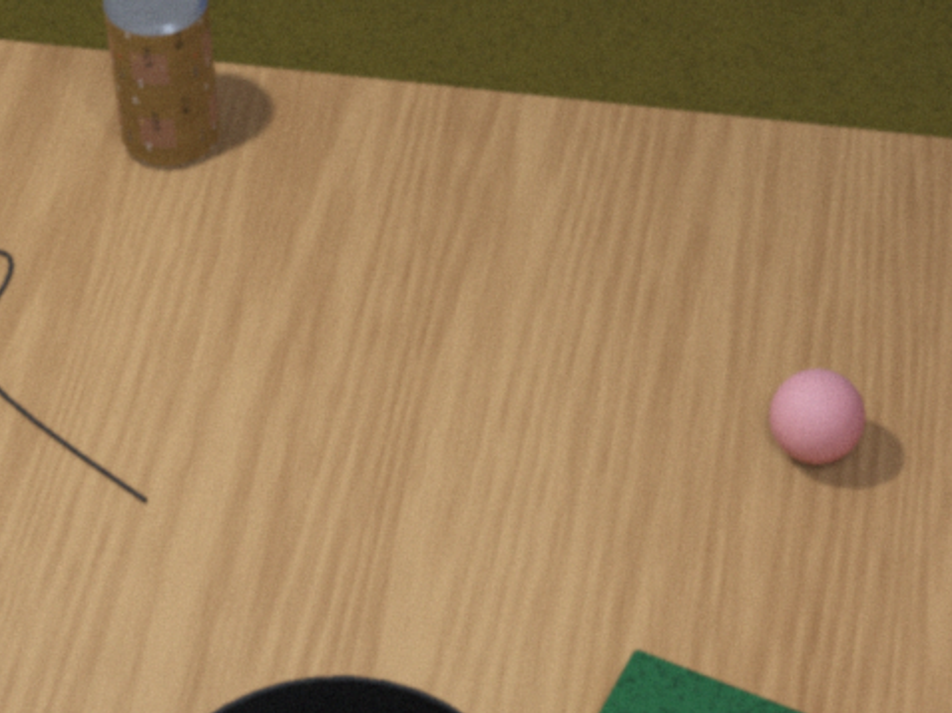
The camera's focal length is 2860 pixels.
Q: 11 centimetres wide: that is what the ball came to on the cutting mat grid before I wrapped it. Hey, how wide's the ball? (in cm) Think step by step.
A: Physical span = 11.0 cm (your figure)
No estimate is needed, so the answer is 11.0 cm.
